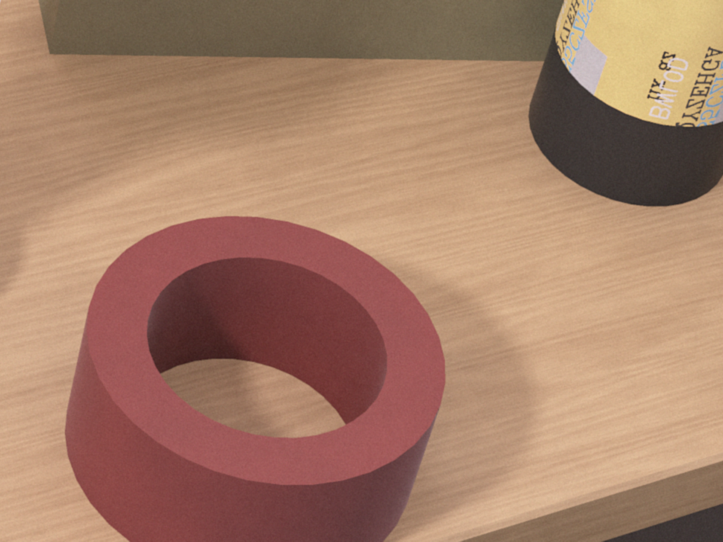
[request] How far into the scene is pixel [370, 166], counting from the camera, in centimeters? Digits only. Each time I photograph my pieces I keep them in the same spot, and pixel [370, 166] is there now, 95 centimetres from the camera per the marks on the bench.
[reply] 95
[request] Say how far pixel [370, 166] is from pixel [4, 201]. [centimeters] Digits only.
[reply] 12
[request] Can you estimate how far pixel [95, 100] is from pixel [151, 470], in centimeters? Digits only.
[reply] 18
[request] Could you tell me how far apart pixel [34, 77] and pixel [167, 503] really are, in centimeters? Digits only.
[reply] 19
